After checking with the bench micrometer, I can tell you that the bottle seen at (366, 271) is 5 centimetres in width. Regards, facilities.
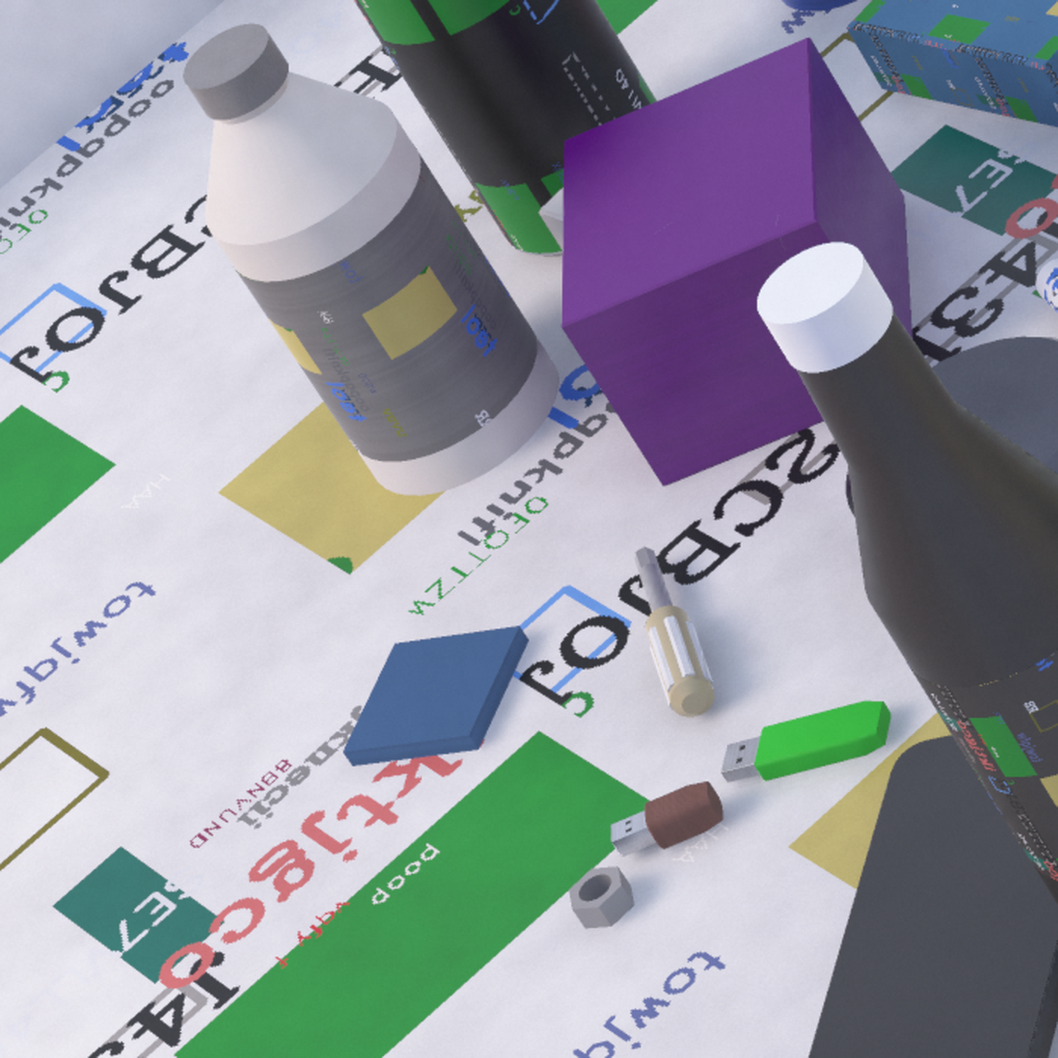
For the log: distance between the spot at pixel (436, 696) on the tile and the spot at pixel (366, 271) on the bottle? I get 10 centimetres.
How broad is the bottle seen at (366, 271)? The answer is 5 centimetres.
